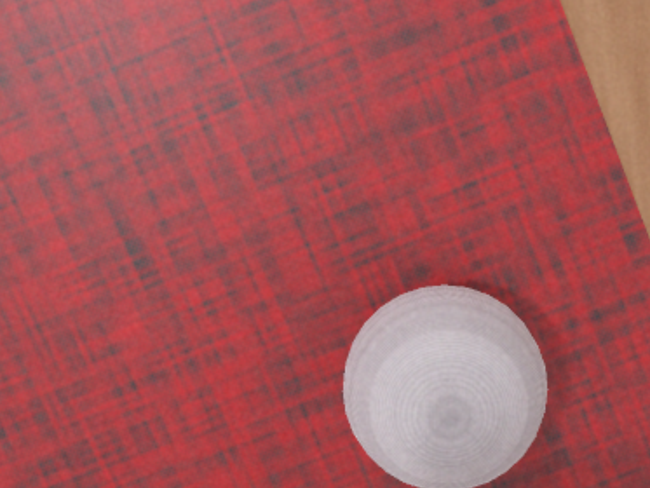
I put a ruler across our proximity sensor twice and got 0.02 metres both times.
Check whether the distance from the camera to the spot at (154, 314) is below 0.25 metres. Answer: No
